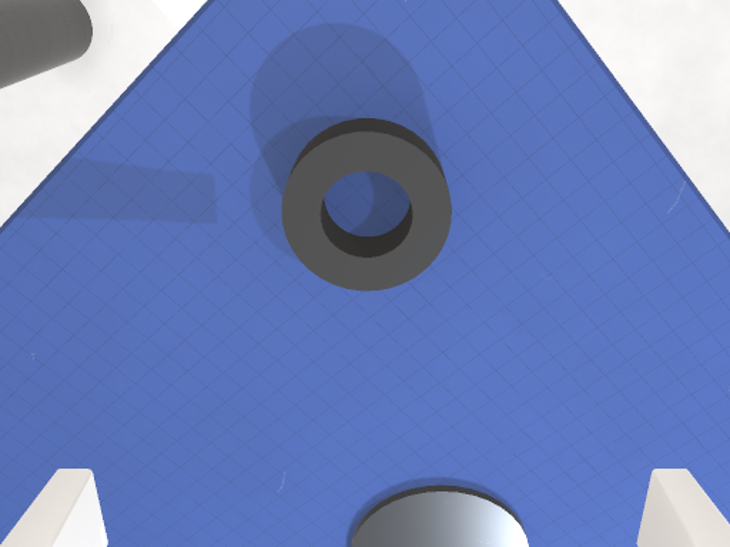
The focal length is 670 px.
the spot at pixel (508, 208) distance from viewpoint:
25.1 centimetres
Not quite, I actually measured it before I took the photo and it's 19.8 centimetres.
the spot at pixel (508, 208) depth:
19.8 centimetres
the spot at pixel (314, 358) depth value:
22.2 centimetres
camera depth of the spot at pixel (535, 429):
23.4 centimetres
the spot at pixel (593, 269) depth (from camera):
20.6 centimetres
